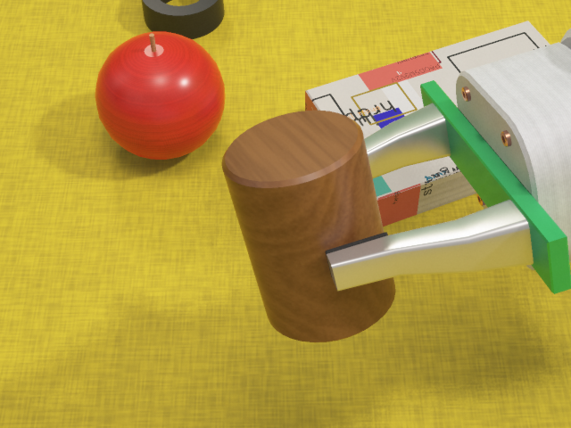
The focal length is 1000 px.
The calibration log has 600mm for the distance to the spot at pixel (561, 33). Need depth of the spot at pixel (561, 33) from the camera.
600mm
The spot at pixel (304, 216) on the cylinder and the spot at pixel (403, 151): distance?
68mm
